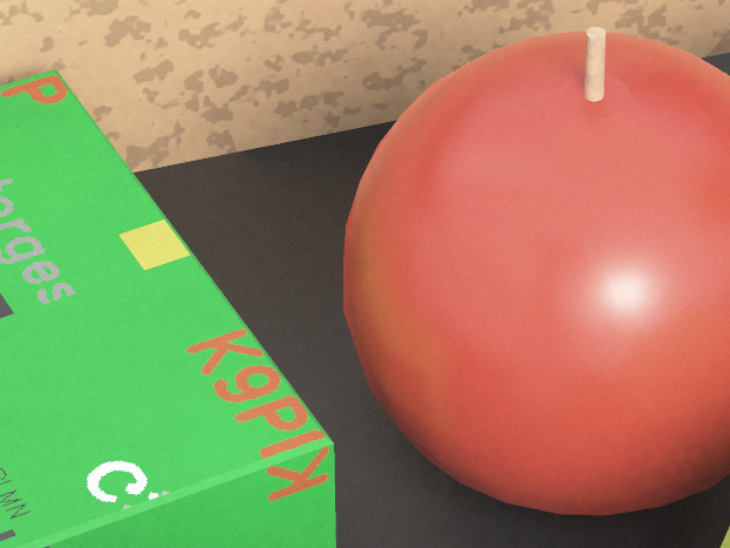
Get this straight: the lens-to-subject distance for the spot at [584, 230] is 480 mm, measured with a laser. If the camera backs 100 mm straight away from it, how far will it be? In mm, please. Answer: 580
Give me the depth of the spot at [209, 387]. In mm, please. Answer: 499
